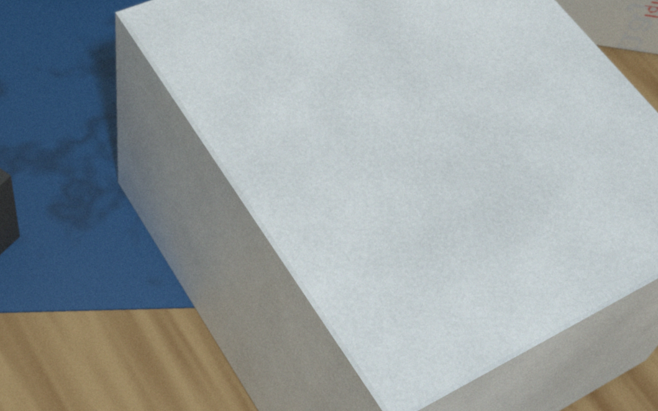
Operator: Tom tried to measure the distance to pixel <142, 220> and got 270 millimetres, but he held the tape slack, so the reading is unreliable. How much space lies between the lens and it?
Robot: Pixel <142, 220> sits about 308 millimetres away.
